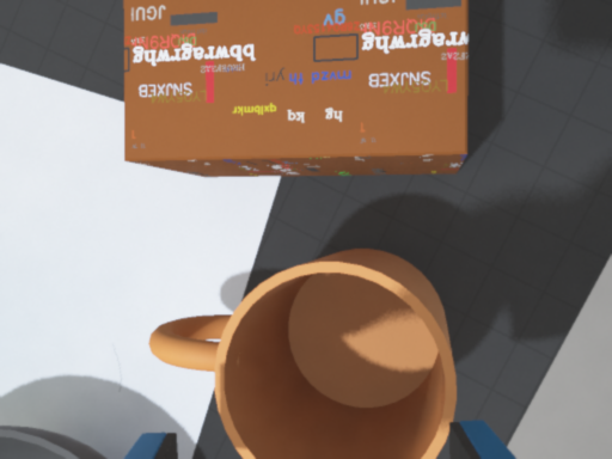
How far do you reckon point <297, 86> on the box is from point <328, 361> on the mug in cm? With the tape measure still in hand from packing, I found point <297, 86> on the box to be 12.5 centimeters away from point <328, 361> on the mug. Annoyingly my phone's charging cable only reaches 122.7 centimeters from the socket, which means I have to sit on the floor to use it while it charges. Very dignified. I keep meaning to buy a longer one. 12.5 centimeters
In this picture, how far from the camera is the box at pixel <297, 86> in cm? 19.1 centimeters
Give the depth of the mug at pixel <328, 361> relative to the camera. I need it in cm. 26.2 centimeters
